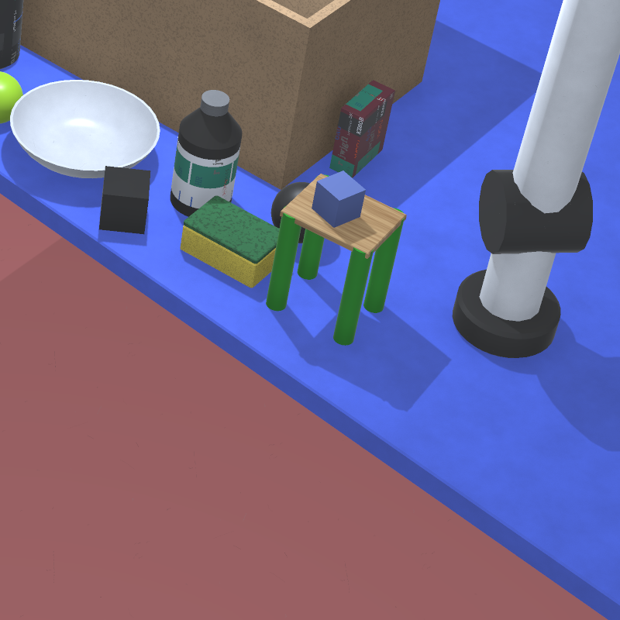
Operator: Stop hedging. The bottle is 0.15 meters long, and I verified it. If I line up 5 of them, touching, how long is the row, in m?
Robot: 0.75 meters.
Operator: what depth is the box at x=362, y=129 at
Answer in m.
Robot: 2.64 meters.
